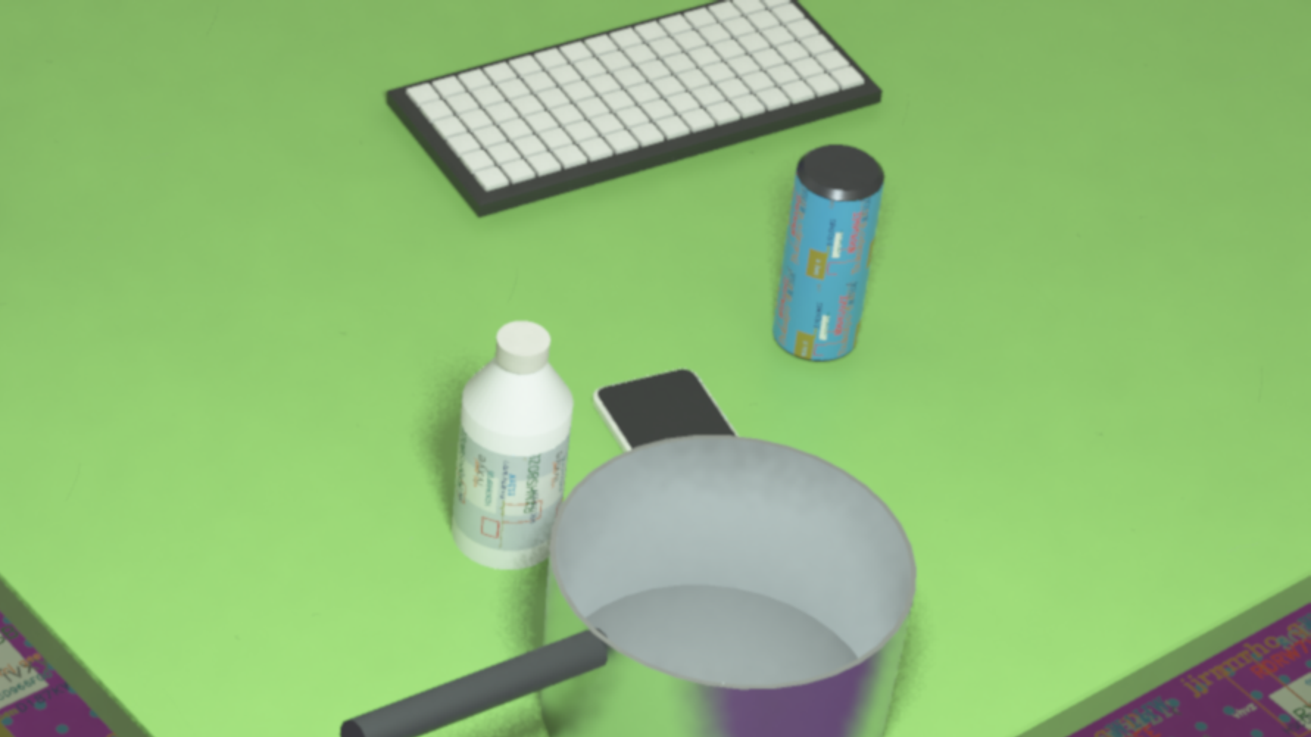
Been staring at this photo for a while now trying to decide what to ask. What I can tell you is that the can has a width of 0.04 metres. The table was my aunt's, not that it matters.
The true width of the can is 0.04 metres.
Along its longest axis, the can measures 0.11 metres.
